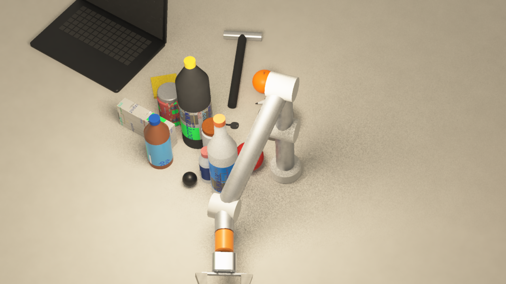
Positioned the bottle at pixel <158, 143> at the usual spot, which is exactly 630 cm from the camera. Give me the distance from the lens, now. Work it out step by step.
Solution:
Distance = 630.0 cm (from the question)
Answer: 630.0 cm
